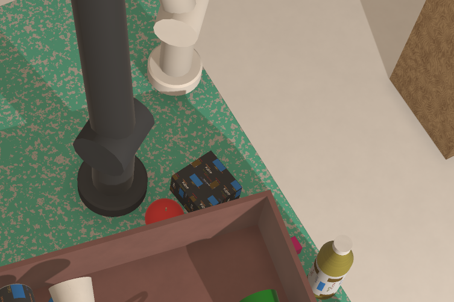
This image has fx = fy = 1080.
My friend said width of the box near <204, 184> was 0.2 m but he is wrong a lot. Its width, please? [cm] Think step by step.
Distance: about 189.4 cm
Edge pixels: (180, 203), (229, 171)
Size in the image = sqrt((229 - 180)^2 + (203 - 171)^2) = 59 px
Physical size = distance * size in the image / focal length = 189.4 * 59 / 1080 = 10.3 cm
